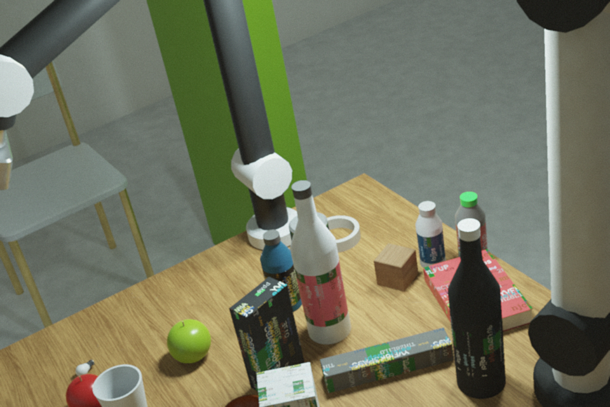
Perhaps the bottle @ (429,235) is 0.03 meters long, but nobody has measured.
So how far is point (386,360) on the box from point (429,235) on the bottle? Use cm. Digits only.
28

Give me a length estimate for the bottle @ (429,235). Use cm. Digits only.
12

